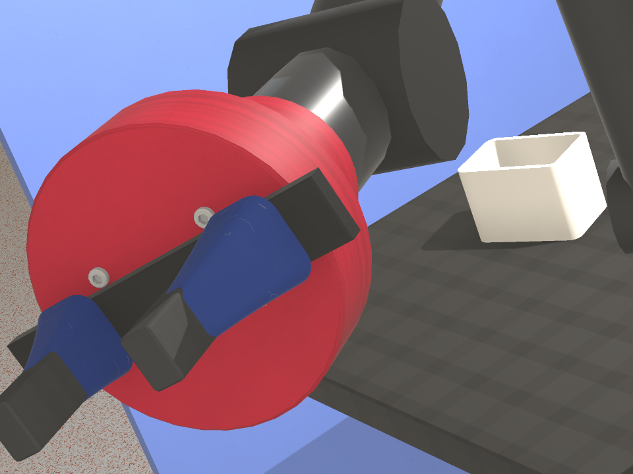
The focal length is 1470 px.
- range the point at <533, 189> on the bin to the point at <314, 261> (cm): 82.2
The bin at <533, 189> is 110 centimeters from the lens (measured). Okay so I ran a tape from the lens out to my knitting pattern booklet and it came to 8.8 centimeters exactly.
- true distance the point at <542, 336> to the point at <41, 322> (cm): 68.9
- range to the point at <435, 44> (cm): 43.7
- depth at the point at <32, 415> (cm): 30.1
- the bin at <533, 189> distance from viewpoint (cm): 110
